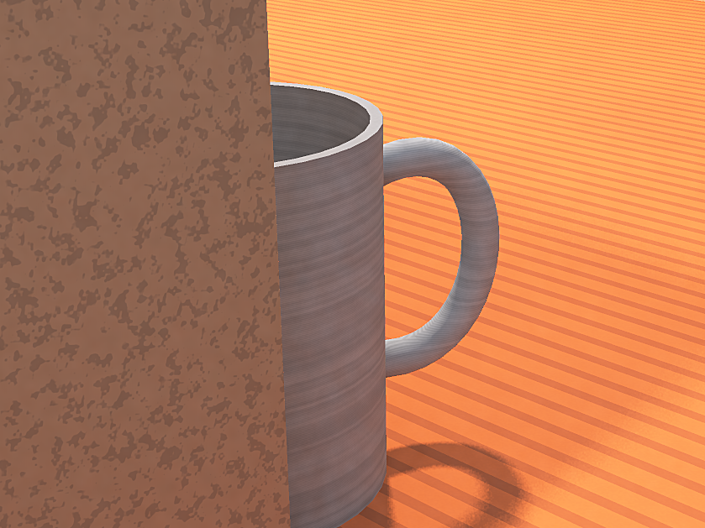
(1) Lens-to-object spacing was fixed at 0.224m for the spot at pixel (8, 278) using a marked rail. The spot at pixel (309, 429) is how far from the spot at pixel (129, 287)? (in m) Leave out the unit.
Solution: 0.123
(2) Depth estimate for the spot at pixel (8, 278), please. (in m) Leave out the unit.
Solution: 0.224
